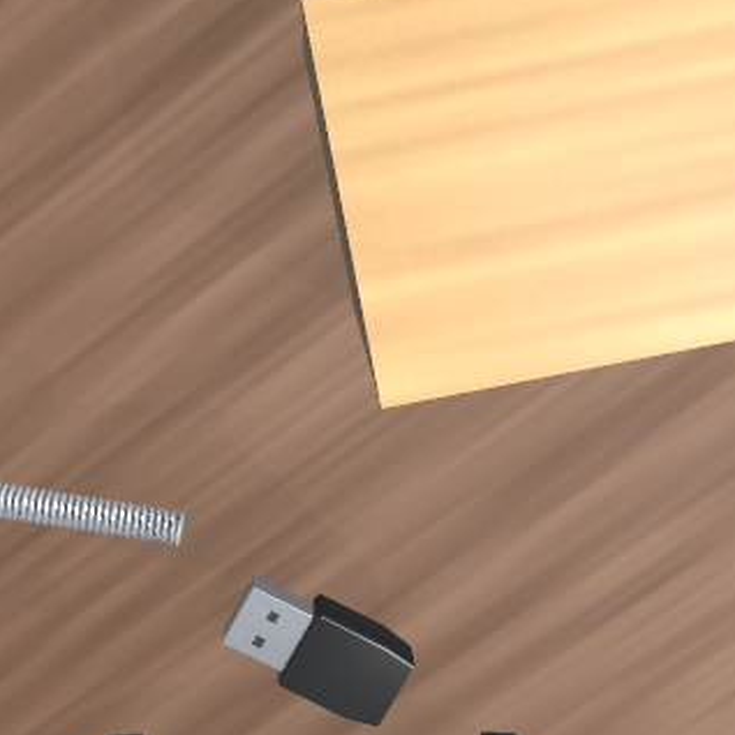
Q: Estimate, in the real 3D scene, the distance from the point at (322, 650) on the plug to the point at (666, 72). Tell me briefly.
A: Estimated: 11.1 cm.
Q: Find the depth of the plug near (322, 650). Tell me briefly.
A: 15.4 cm or so.
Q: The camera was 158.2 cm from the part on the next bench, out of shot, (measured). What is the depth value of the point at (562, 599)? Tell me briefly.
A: I'd say 16.2 cm.
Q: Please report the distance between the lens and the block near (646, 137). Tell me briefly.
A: Estimated at 8.8 cm.
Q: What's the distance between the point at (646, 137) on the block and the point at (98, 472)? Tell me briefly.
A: Approximately 10.7 cm.
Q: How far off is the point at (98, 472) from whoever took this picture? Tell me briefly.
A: Roughly 15 cm.
